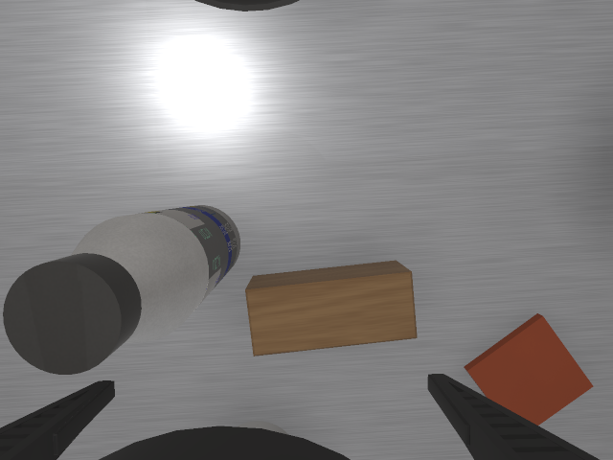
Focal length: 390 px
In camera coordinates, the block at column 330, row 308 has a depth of 21.2 cm.
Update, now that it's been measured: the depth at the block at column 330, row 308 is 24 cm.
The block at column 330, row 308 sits 24 cm from the camera.
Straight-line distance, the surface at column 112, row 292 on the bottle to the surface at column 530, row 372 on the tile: 29.1 cm.
